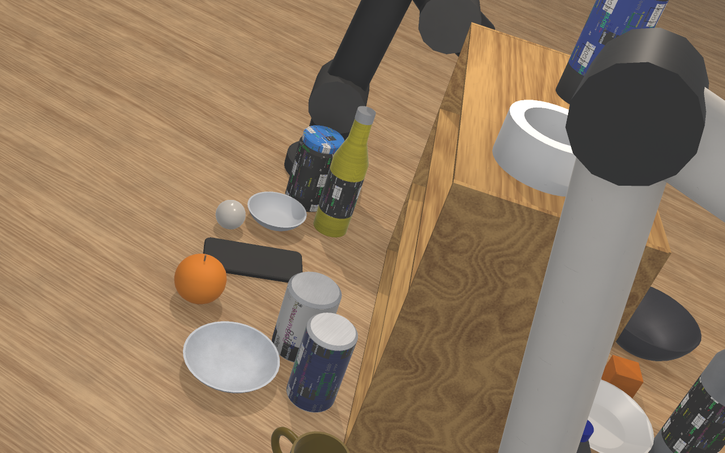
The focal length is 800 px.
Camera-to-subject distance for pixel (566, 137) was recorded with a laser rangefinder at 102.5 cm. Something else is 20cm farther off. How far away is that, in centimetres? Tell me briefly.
Going by the figure you gave, it's 122.5cm.

